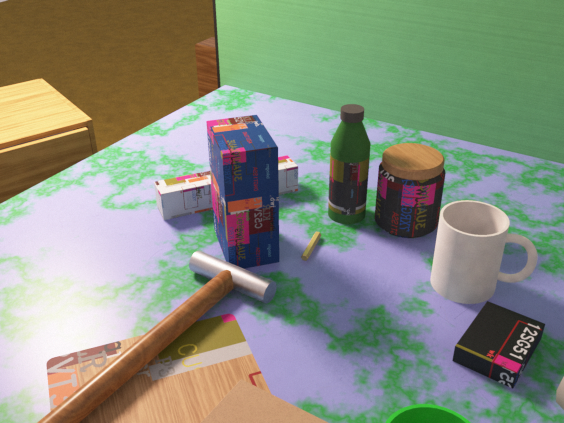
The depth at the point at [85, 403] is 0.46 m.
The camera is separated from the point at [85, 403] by 0.46 m.
